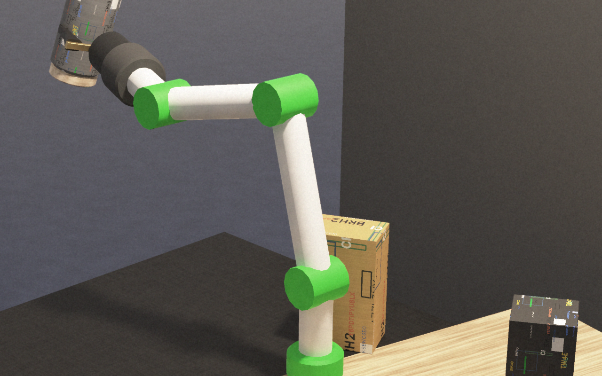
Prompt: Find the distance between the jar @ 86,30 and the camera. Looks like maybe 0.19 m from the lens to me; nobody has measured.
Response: 1.95 m

